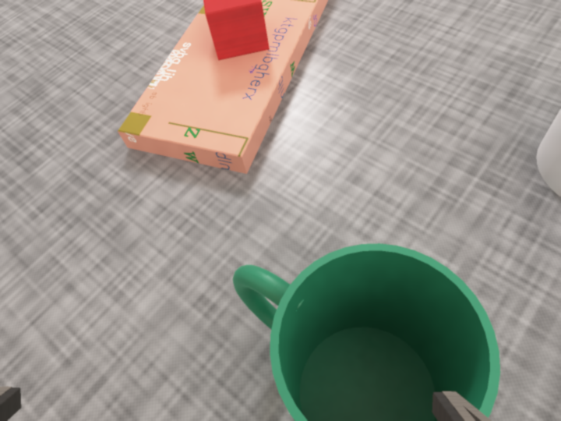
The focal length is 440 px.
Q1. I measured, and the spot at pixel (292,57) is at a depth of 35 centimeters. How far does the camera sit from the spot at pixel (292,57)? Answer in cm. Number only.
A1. 35

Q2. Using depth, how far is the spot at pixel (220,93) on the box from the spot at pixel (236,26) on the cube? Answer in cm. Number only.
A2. 5.1

